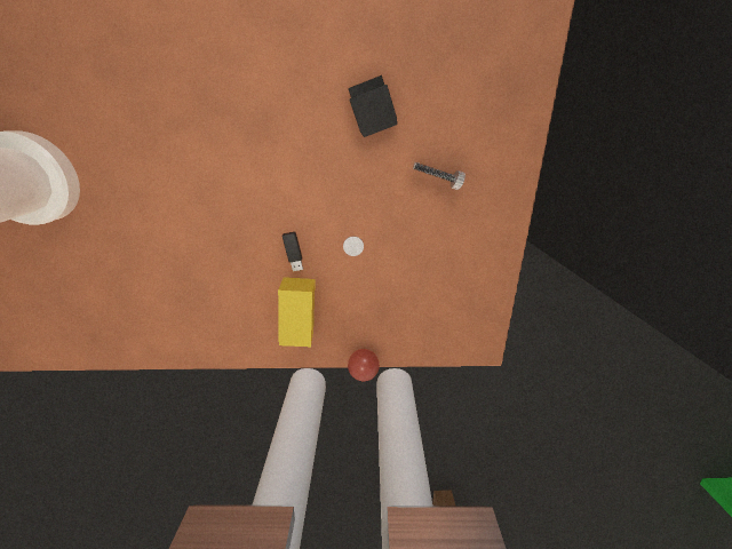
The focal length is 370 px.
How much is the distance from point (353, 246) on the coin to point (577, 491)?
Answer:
1926 mm
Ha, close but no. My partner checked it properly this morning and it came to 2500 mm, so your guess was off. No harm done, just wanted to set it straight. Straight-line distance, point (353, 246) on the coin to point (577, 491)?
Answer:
2500 mm
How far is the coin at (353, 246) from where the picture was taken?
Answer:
542 mm
